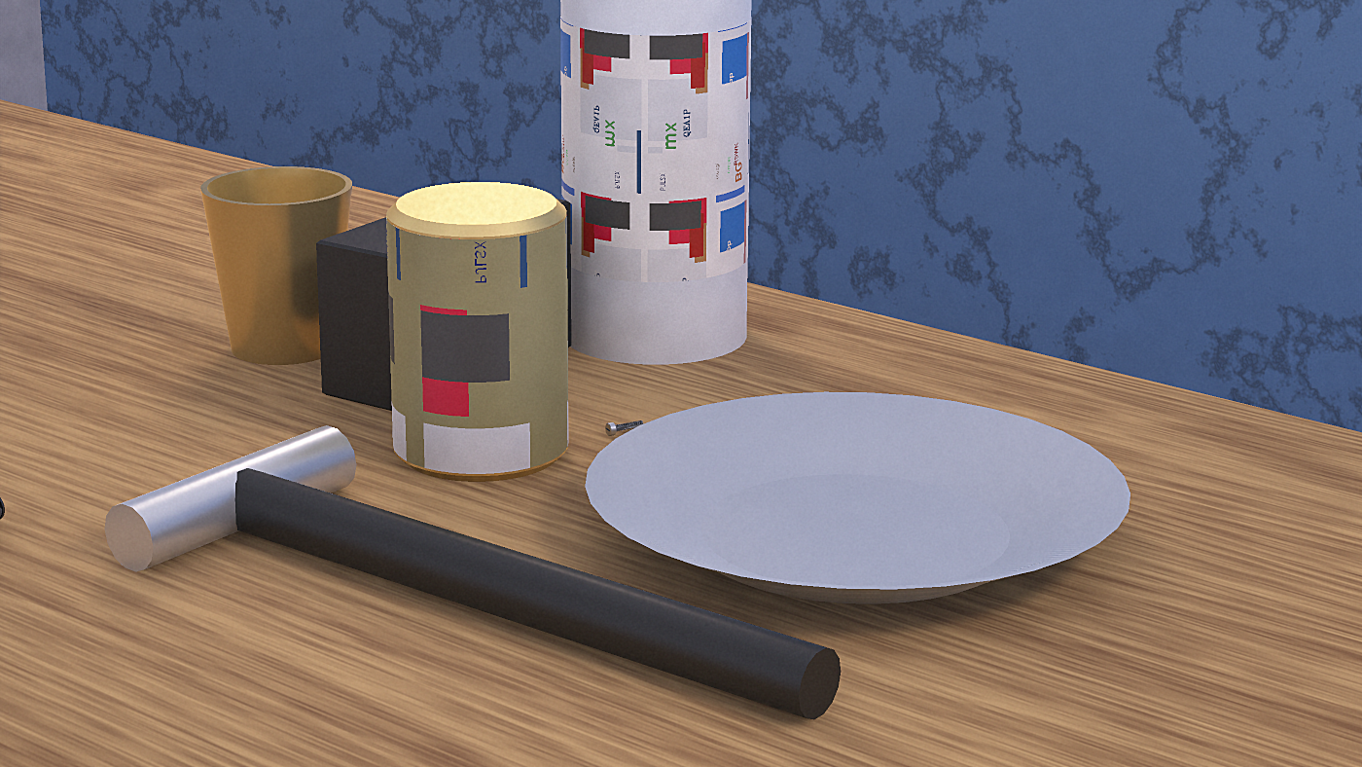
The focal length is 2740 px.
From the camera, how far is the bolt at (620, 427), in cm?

118.5 centimetres.

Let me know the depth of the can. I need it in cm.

110.6 centimetres.

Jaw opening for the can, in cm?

7.3 centimetres.

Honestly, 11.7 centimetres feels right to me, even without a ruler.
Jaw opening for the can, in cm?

7.3 centimetres.

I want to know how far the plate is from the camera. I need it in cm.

111 centimetres.

